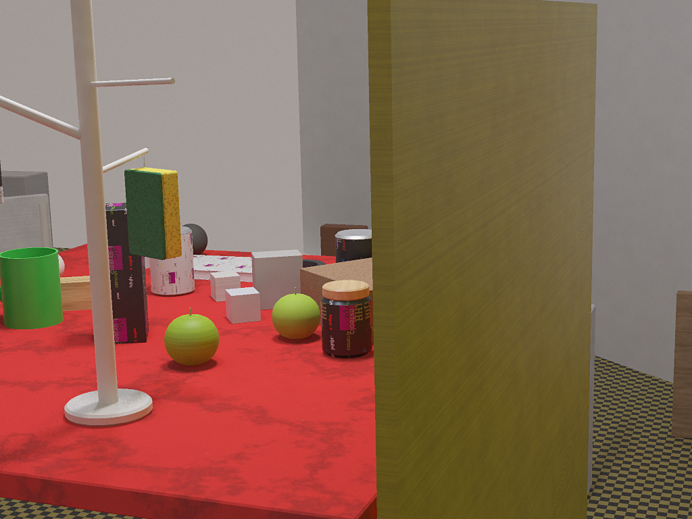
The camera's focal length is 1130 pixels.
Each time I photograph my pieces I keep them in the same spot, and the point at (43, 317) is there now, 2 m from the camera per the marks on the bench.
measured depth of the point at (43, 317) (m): 2
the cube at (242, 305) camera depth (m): 2
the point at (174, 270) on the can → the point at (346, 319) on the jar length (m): 0.56
